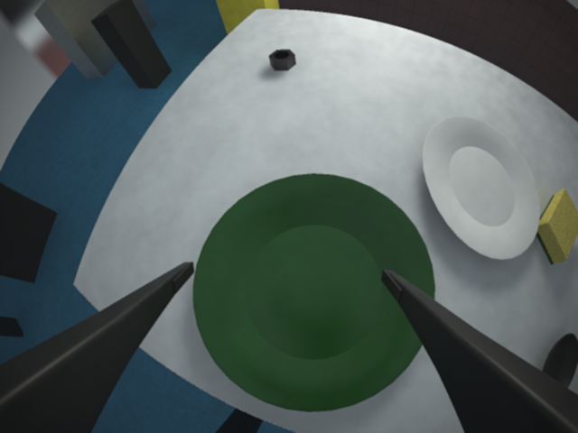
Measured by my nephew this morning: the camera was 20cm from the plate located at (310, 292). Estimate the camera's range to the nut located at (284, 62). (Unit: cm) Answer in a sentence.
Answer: The depth of the nut located at (284, 62) is 28.4cm.
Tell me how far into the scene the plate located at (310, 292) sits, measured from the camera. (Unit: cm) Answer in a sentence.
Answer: The plate located at (310, 292) sits 20cm from the camera.
